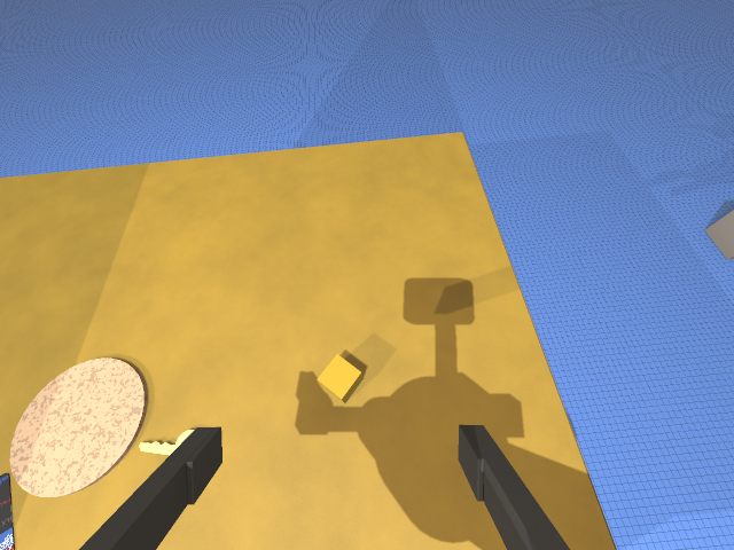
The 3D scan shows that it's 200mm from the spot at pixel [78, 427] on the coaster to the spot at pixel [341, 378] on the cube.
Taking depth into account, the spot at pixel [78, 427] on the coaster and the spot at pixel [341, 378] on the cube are 200mm apart.
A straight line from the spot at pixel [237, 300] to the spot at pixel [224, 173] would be 171mm long.
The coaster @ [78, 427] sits 235mm from the camera.
